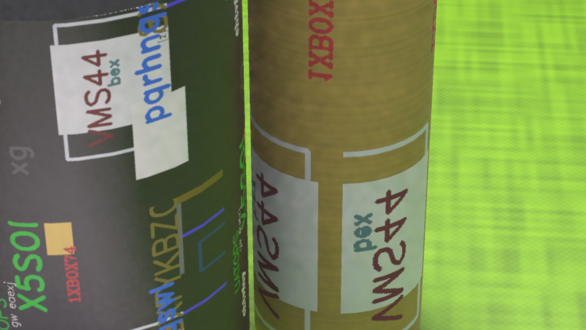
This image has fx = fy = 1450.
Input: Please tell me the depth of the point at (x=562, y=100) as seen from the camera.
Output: 599 mm
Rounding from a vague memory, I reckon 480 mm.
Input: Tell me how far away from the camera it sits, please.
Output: 599 mm
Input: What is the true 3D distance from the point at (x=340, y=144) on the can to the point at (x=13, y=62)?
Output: 116 mm
